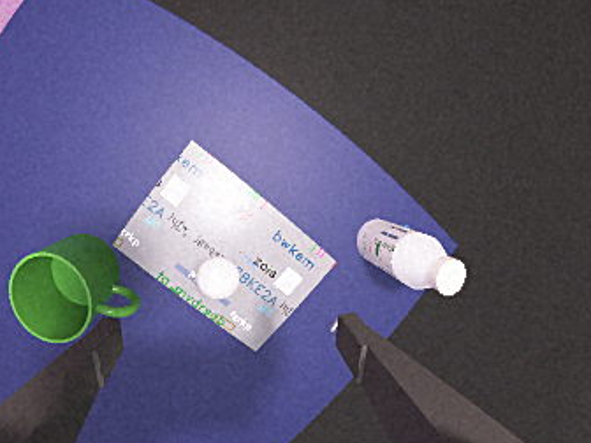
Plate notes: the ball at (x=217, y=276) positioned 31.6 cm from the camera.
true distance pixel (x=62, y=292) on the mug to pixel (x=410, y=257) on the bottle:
38.1 cm
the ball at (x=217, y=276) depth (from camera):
31.6 cm
